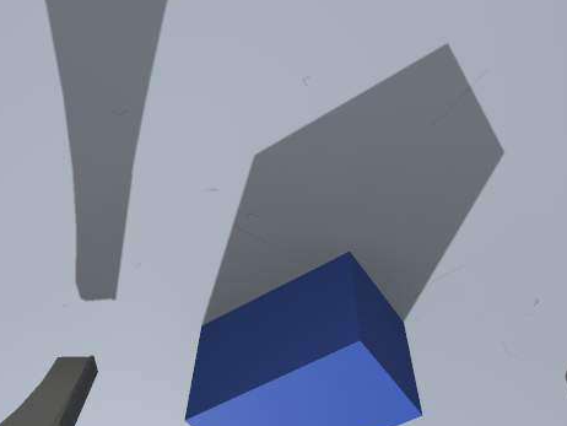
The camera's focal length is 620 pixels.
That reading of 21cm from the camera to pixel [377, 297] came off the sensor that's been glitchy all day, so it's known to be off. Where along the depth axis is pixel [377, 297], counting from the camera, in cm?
12cm
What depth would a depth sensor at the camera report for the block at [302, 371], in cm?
11cm
